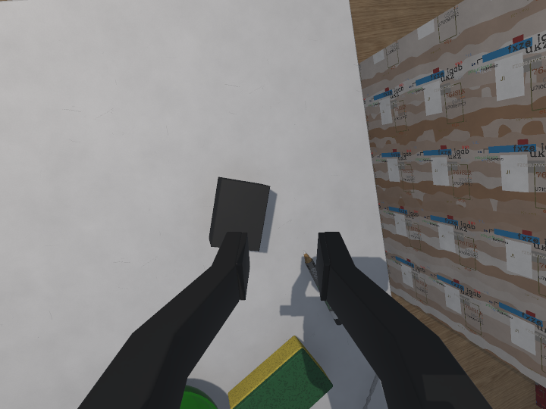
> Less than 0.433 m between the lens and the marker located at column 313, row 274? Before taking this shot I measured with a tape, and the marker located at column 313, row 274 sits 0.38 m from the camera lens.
Yes.
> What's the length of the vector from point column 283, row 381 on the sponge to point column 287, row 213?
0.205 m.
